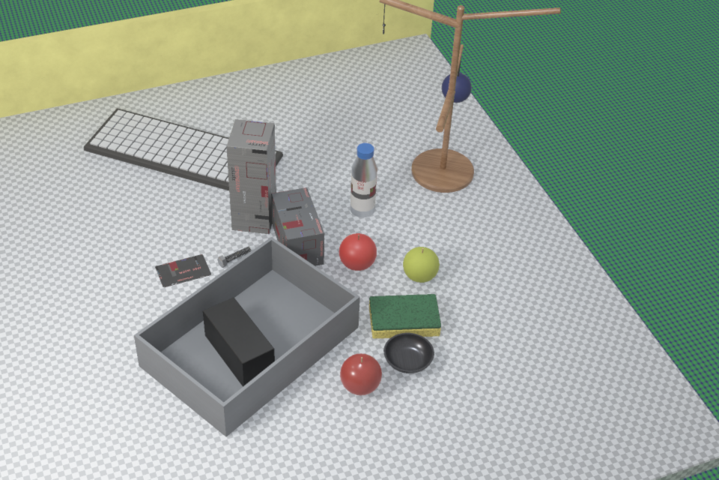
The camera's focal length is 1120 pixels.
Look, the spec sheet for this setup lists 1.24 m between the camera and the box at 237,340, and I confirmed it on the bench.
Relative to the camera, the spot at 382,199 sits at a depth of 1.48 m.
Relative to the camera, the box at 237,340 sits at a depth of 1.24 m.
